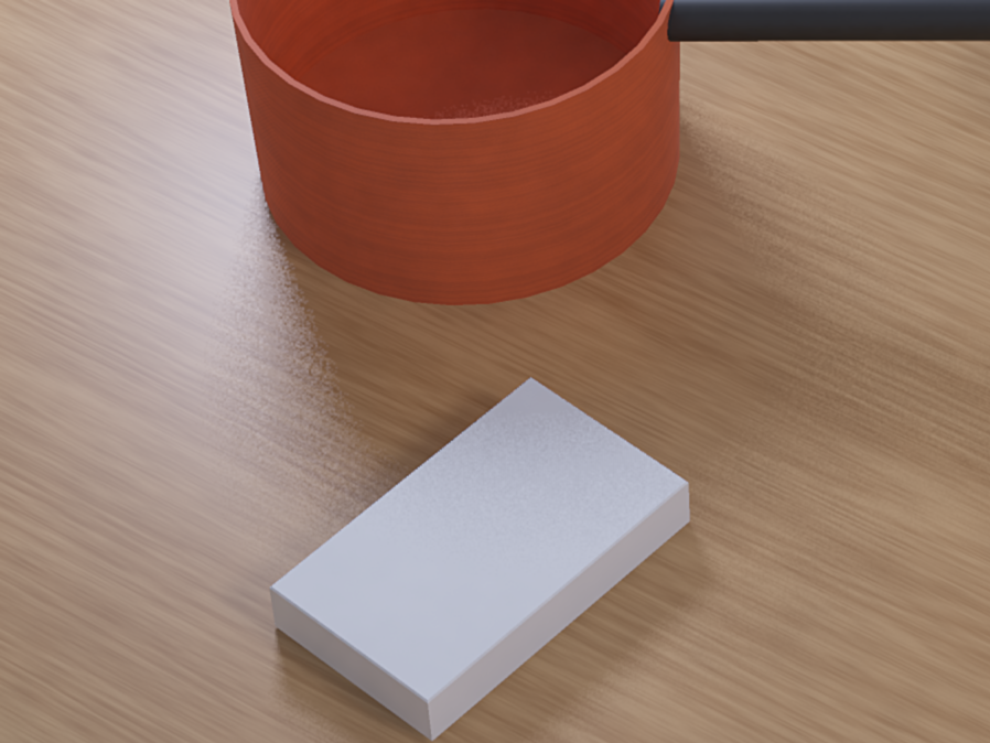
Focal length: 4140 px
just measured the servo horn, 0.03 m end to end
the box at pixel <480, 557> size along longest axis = 0.16 m
